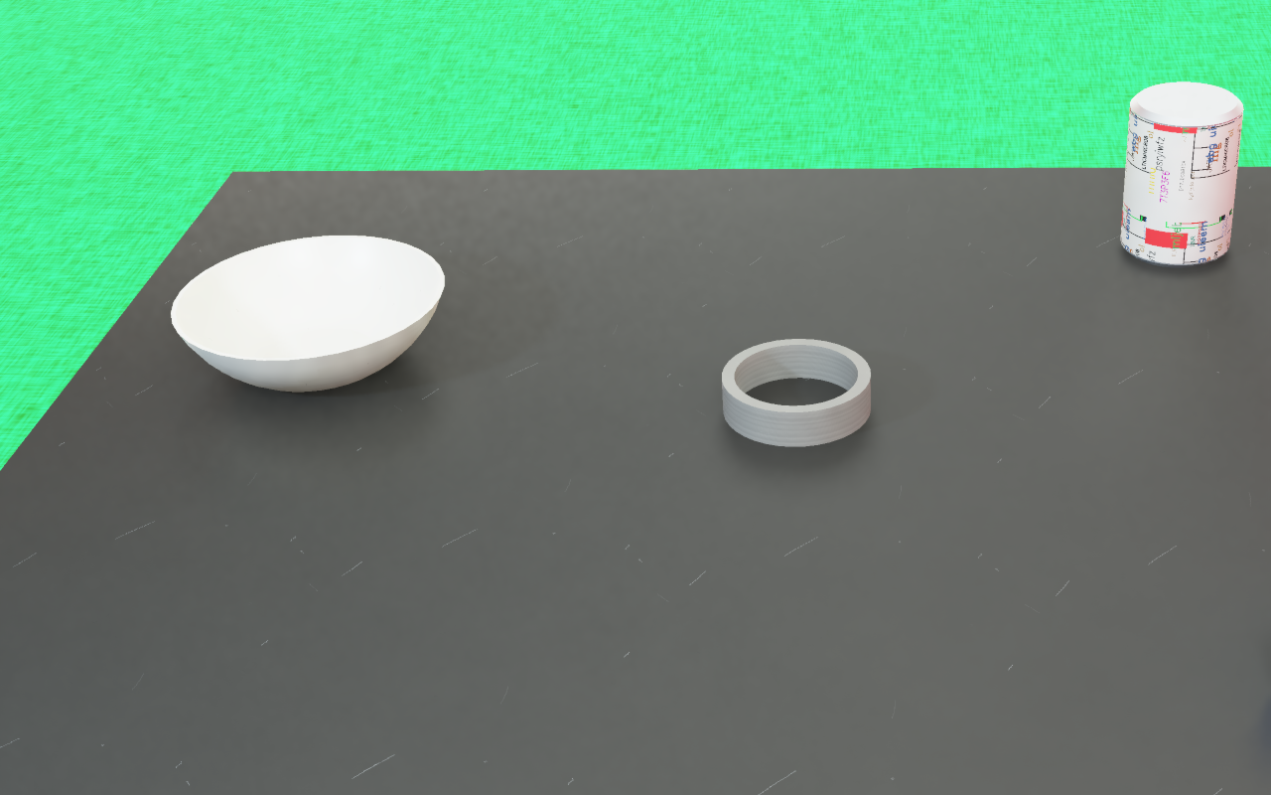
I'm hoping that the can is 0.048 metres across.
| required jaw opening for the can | 0.073 metres |
